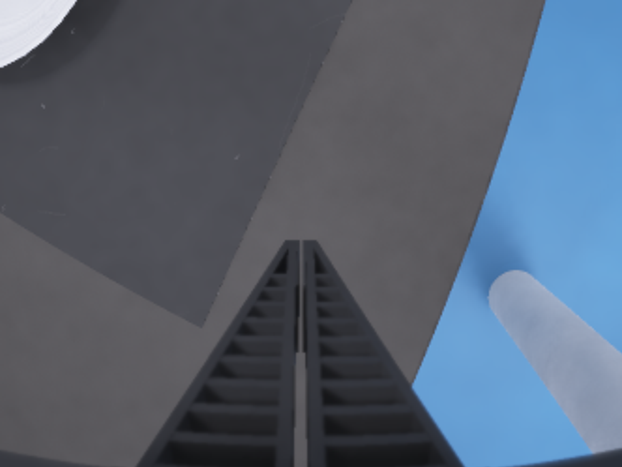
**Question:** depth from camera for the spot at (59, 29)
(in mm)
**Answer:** Approximately 263mm.

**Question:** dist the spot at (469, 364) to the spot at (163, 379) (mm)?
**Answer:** roughly 770mm

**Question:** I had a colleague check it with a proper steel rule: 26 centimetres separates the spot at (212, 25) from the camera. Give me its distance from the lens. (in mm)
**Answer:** I'll go with the given 260mm.

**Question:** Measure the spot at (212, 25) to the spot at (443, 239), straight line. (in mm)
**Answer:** 152mm

